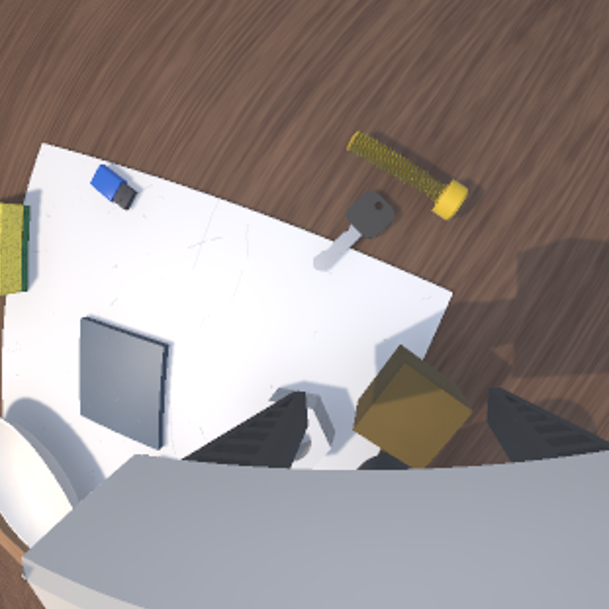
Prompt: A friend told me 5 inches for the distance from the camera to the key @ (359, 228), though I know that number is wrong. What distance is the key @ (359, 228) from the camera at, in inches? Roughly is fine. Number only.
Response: 7

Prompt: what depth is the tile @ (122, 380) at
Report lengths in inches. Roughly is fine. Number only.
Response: 8

